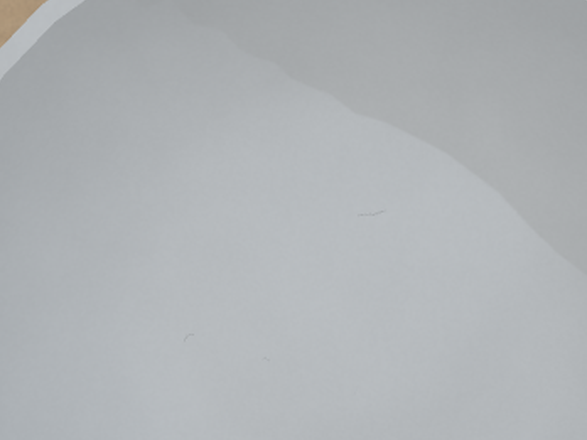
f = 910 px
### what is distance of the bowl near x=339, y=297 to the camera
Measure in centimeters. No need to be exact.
17 centimetres.

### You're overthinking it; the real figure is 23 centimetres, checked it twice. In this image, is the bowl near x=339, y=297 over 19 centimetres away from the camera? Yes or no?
Yes.

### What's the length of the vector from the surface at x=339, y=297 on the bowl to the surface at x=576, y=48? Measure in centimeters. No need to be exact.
9 centimetres.

